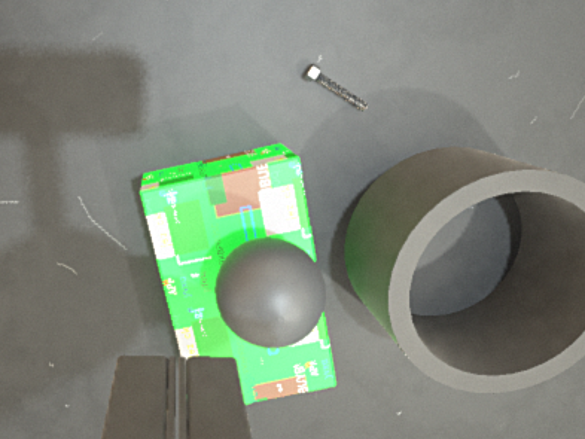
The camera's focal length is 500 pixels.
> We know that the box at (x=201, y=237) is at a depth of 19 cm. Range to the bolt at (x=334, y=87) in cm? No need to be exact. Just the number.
21
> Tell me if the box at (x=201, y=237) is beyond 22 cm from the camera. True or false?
False.
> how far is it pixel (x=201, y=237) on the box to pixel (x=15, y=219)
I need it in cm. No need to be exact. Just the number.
9
